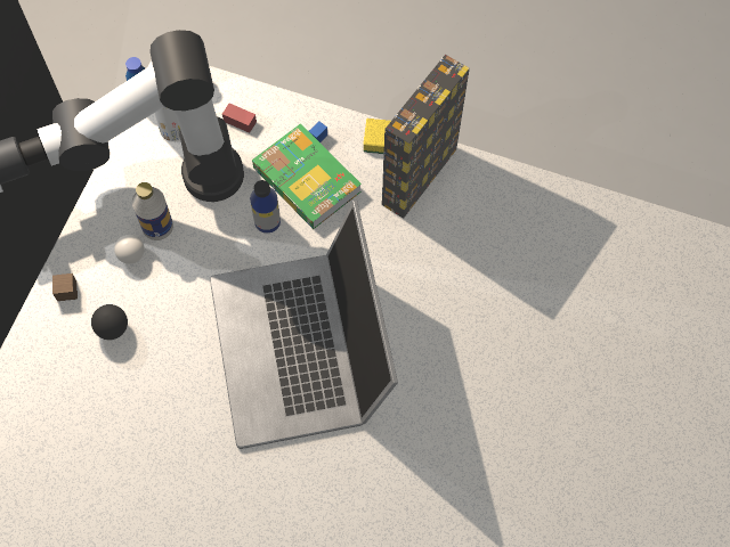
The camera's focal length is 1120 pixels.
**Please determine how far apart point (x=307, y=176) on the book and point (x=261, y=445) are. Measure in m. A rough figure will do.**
0.5 m.

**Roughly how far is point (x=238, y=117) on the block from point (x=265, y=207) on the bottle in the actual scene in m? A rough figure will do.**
0.3 m.

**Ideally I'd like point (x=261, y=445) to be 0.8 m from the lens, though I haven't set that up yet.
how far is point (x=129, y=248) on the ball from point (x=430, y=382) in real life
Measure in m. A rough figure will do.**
0.6 m.

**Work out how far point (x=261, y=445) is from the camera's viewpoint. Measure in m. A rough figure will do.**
2 m.

